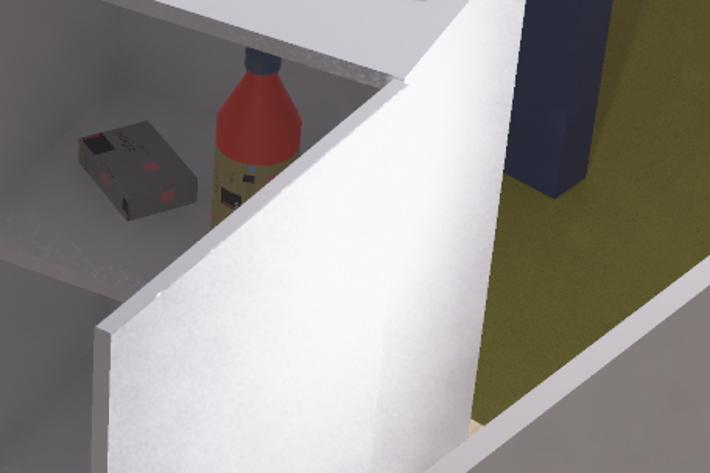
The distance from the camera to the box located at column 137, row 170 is 2.5 m.
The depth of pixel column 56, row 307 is 2.7 m.
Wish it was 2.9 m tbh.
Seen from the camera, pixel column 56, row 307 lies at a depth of 2.7 m.
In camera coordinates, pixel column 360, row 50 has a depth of 2.2 m.
